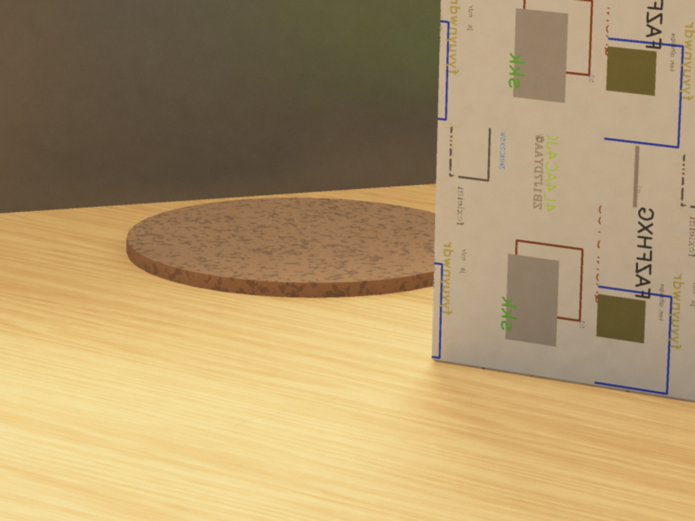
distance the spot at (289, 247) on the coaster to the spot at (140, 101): 3.3 in
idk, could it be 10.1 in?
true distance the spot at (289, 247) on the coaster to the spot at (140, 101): 3.3 in
